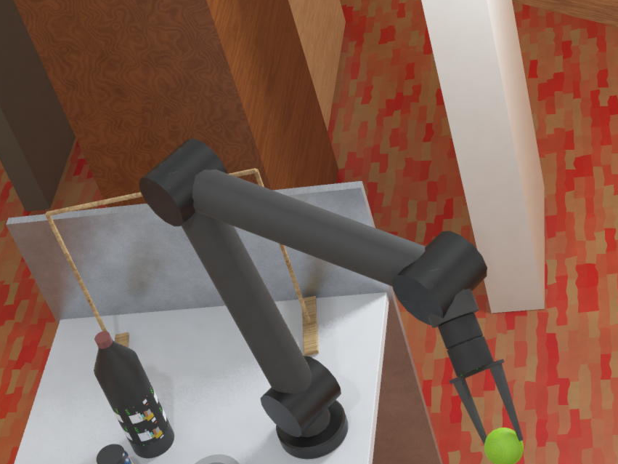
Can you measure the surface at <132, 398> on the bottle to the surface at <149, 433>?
Approx. 11 centimetres.

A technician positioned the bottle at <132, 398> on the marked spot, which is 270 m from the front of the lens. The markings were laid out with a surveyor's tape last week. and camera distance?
I think there's been a mix-up: it looks like 273 centimetres, not 270 m.

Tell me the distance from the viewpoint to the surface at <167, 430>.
Approx. 283 centimetres.

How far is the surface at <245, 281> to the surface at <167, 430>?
Approx. 46 centimetres.

